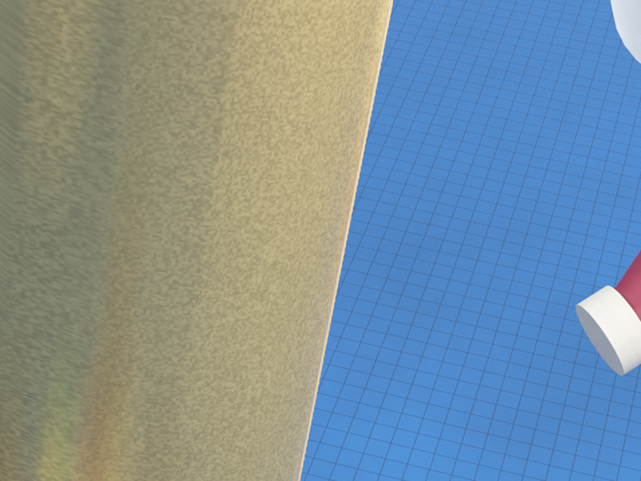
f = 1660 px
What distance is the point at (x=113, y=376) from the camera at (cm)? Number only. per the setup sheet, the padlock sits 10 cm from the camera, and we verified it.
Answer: 27.7
